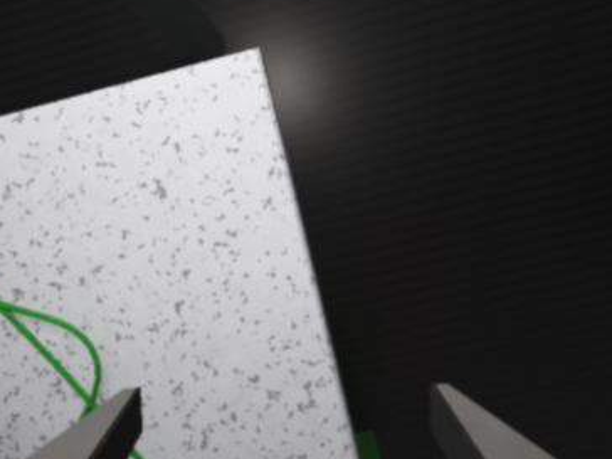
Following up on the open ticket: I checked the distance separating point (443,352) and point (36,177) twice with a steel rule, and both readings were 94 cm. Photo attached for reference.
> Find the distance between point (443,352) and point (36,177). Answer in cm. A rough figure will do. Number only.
94
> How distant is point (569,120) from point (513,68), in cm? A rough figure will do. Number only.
16
